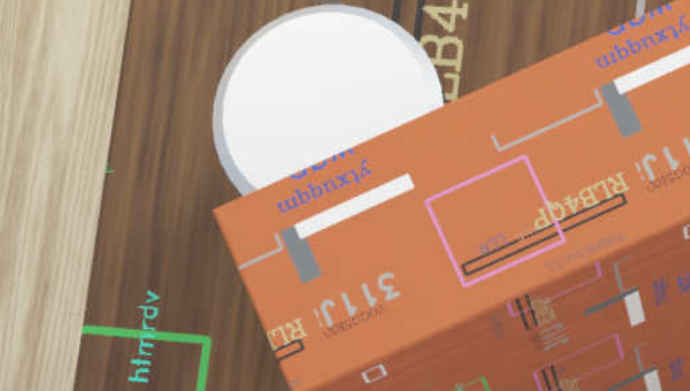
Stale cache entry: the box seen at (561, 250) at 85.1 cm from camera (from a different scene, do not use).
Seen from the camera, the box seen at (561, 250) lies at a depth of 98.2 cm.
